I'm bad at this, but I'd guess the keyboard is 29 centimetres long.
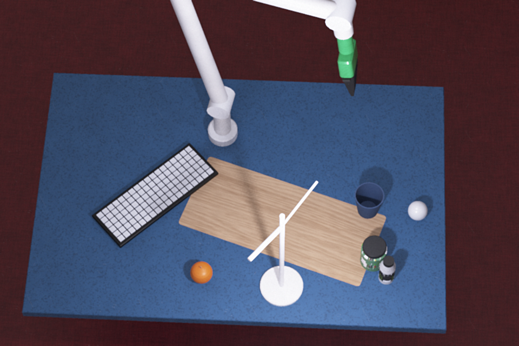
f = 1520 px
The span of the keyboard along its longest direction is 36 centimetres.
